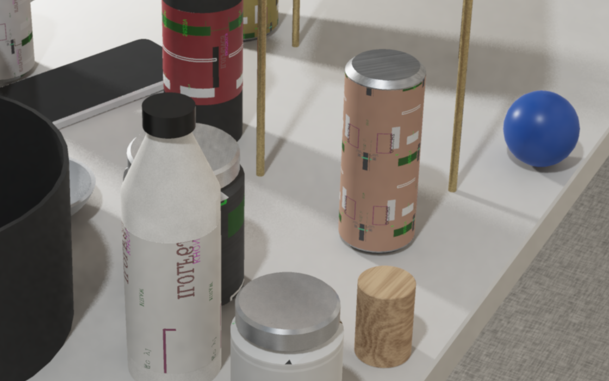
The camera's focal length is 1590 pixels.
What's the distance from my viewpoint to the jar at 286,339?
~33.6 inches

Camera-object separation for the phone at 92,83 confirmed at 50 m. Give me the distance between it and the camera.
That 50 m doesn't fit this picture. I'd estimate 50.1 inches.

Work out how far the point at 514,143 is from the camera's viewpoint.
~46.1 inches

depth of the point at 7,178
~41.6 inches

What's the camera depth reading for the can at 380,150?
~41 inches

